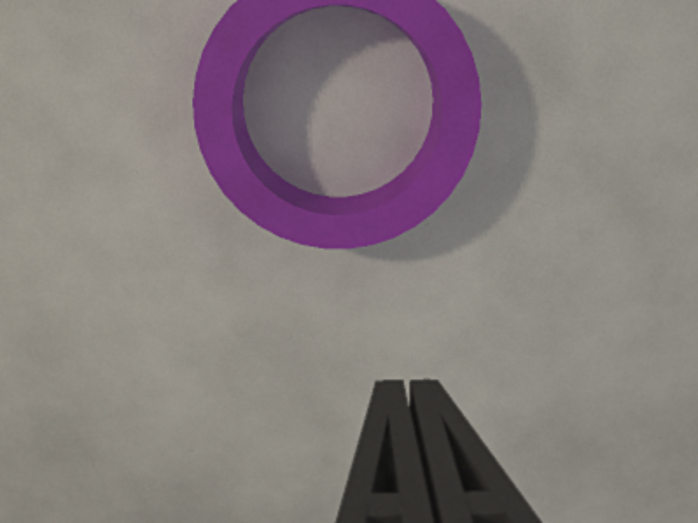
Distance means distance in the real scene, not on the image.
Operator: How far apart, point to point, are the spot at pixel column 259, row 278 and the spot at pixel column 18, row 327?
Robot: Looks like 0.114 m.
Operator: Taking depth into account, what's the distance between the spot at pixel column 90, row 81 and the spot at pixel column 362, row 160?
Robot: About 0.113 m.
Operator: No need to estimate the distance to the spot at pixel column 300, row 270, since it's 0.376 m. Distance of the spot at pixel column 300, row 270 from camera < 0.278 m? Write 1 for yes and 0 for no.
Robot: 0
